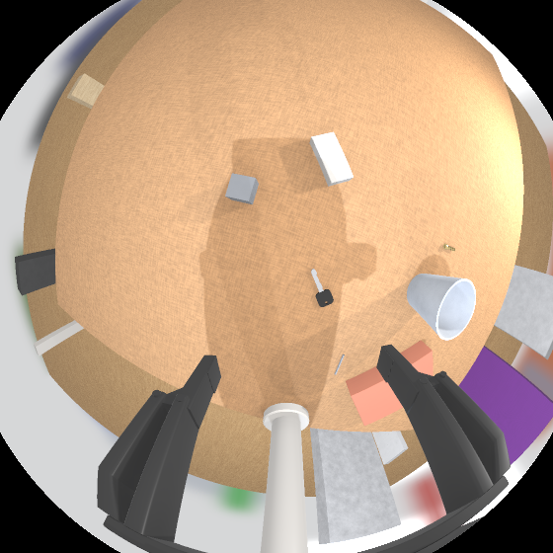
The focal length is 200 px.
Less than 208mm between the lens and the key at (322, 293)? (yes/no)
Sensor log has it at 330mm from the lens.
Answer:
No
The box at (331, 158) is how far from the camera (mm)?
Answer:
Approx. 260mm
